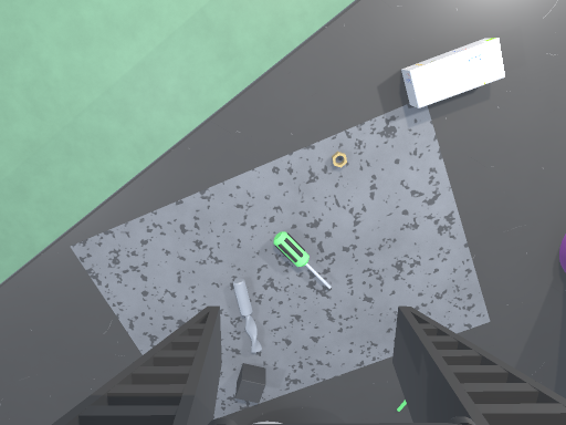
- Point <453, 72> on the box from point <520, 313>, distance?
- around 28.8 cm
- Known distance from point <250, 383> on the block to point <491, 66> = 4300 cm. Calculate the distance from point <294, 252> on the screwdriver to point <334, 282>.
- around 6.5 cm
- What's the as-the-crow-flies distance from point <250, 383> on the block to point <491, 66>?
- 4300 cm can't be right. It looks like about 39 cm.
